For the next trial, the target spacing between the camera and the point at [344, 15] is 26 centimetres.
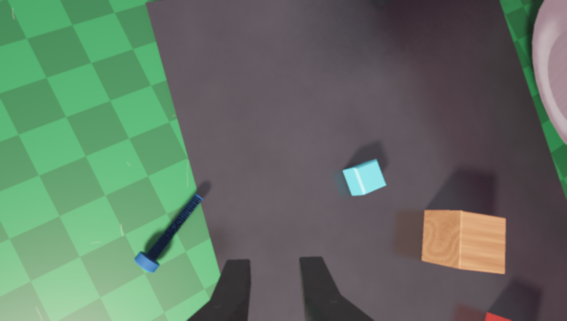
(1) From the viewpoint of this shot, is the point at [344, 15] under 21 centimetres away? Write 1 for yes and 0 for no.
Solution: 0
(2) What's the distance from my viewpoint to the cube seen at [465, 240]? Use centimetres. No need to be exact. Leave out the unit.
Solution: 24
